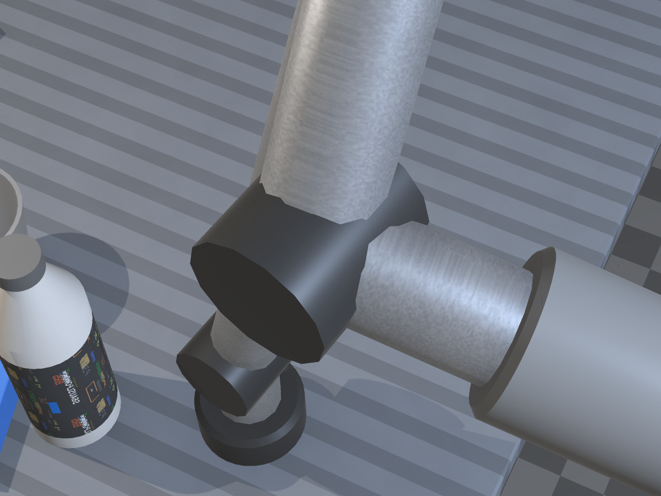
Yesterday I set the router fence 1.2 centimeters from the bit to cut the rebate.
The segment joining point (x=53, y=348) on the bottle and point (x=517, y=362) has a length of 40.8 centimeters.
